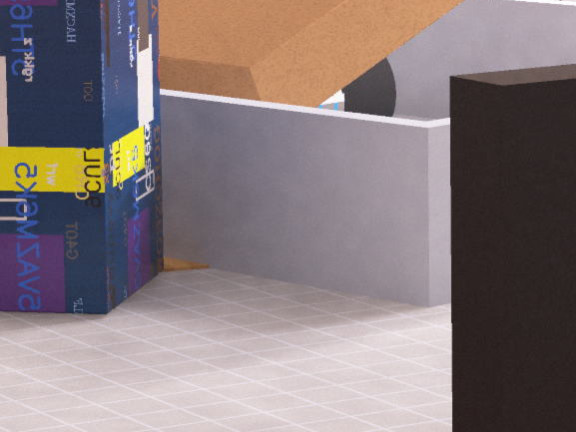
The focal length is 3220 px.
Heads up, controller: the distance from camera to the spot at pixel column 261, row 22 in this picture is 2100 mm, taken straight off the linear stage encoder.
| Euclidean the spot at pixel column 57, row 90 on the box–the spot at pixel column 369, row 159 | 189 mm. |
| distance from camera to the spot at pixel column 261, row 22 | 2100 mm. |
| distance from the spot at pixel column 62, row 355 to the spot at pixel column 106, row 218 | 116 mm. |
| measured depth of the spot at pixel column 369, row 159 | 1870 mm. |
